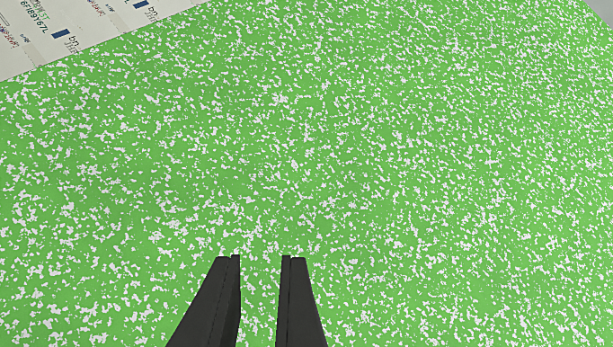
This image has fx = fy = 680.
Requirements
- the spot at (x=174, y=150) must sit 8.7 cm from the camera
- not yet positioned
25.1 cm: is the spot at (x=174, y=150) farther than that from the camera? Yes
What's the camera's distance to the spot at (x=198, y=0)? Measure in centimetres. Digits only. 183.3
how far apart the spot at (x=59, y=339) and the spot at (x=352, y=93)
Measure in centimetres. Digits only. 36.8
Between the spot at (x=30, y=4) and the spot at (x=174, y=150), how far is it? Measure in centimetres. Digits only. 124.3
